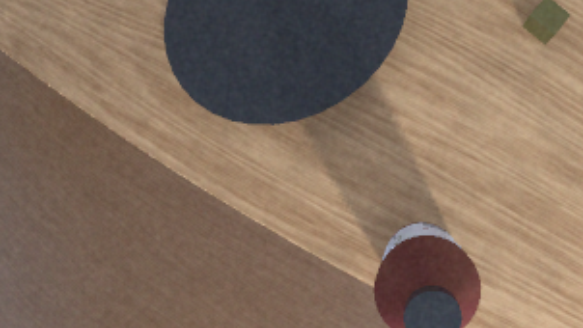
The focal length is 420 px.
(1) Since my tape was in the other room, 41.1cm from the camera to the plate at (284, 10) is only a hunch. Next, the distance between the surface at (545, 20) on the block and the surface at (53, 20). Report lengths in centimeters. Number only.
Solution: 61.9
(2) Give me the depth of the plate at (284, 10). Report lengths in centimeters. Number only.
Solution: 42.6
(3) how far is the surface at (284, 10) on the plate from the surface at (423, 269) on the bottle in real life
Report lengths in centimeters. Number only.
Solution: 30.9
